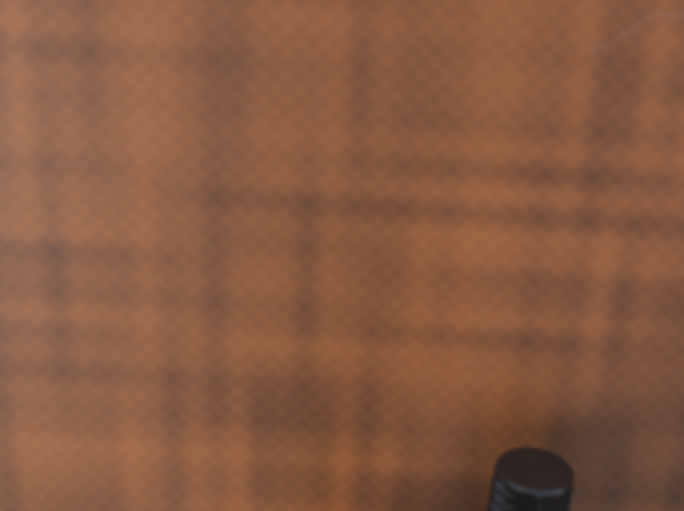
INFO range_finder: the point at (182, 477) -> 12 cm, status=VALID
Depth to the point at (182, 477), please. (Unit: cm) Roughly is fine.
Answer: That's 12 cm.
